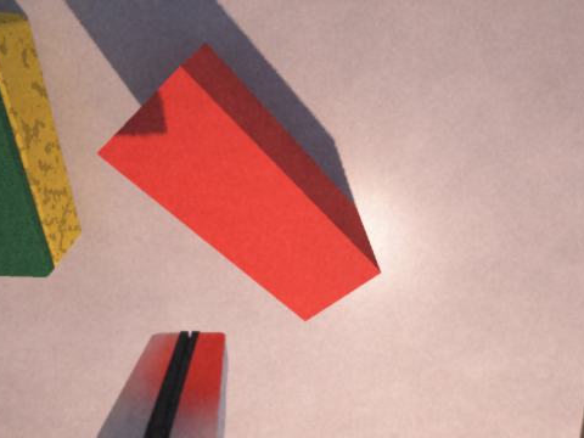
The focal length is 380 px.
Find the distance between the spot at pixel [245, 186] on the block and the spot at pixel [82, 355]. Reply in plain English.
They're about 7.1 inches apart.
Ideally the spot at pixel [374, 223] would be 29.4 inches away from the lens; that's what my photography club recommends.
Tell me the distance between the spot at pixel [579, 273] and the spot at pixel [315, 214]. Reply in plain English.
roughly 7.1 inches
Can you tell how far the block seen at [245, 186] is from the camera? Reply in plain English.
4.9 inches from the camera.
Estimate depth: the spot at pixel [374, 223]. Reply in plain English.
Maybe 7.6 inches.
